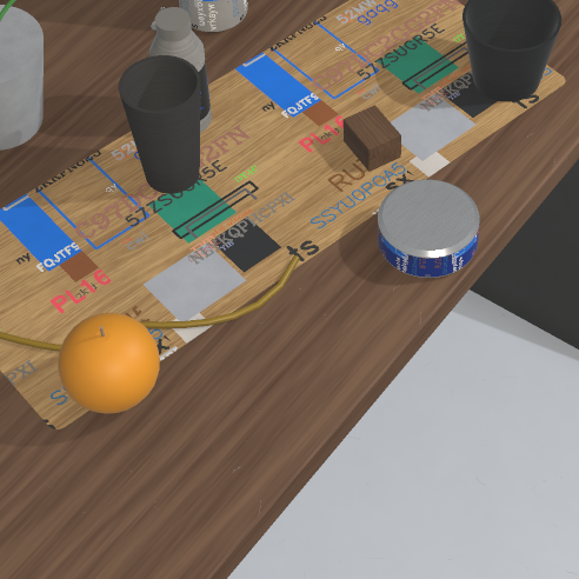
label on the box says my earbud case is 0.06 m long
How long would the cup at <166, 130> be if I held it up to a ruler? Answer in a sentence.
Along its longest axis, the cup at <166, 130> measures 0.12 m.

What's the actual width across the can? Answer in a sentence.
The span of the can from edge to edge is 0.08 m.

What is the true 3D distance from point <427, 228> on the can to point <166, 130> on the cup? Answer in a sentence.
The Euclidean distance from point <427, 228> on the can to point <166, 130> on the cup measures 0.23 m.

